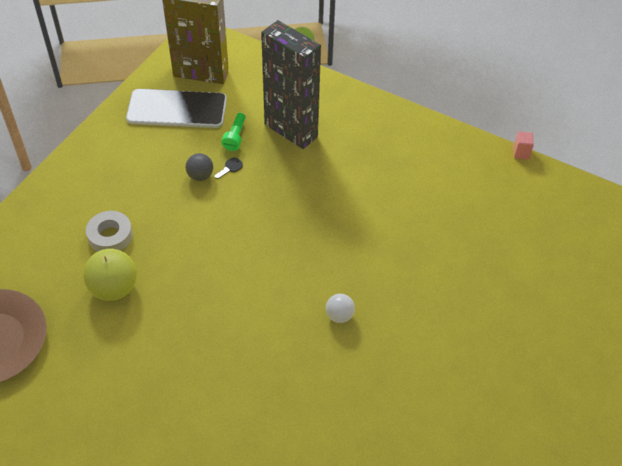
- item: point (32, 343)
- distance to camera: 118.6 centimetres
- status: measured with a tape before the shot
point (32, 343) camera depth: 118.6 centimetres
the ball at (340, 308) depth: 119.8 centimetres
